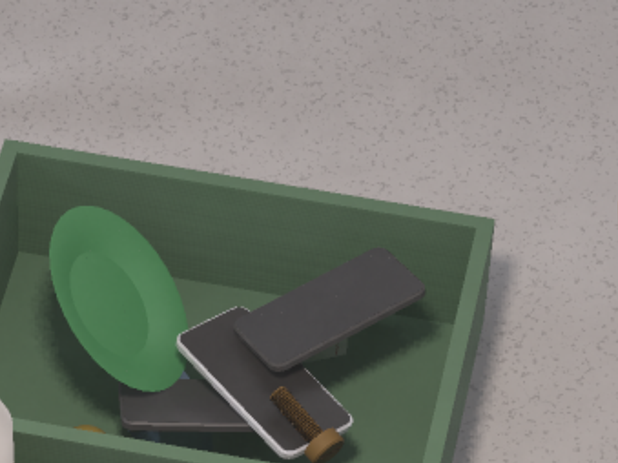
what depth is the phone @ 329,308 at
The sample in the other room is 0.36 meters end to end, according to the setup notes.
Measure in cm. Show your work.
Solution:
True size ≈ 14.4 cm
Opposite edges: (252, 349), (407, 267)
Size in pixels = sqrt((407 - 252)^2 + (349 - 267)^2) = 175 px
Focal length ≈ 3980 px
Distance from the camera = focal length * true size / size in pixels = 3980 * 14.4 / 175 = 327.5 cm
